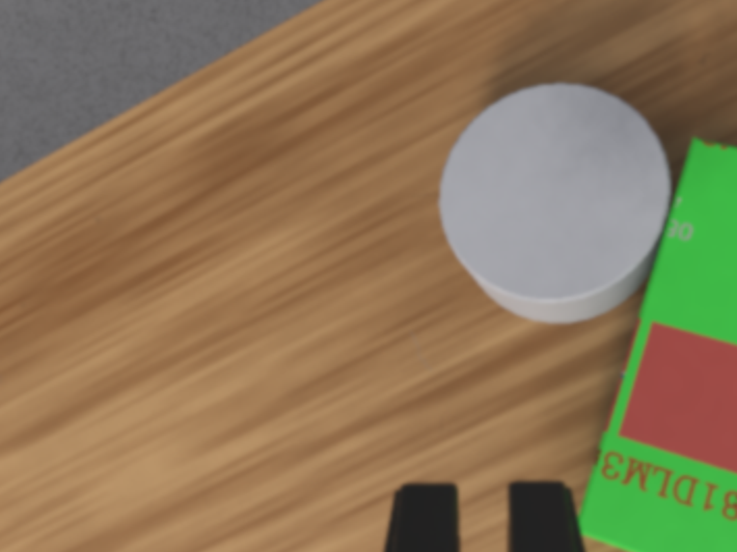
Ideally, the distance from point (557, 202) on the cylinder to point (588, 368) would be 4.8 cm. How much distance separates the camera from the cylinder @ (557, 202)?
Depth: 16.9 cm.
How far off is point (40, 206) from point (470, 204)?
roughly 14.7 cm
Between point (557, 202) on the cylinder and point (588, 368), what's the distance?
~4.5 cm
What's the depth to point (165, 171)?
24 cm.
